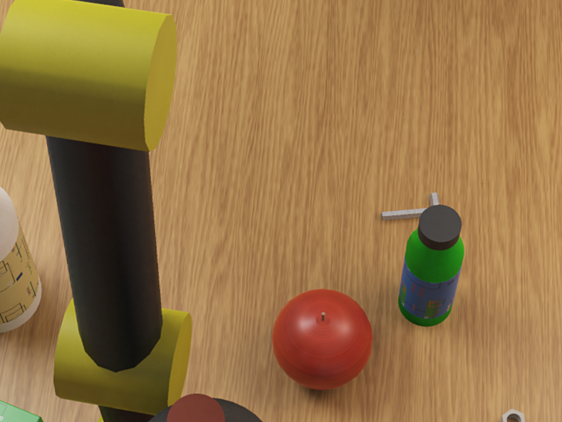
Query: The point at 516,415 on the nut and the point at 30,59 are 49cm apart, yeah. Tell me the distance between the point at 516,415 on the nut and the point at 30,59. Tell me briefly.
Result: From what you told me, 49cm.
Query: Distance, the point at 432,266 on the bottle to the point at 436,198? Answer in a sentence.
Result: I get 12.6cm.
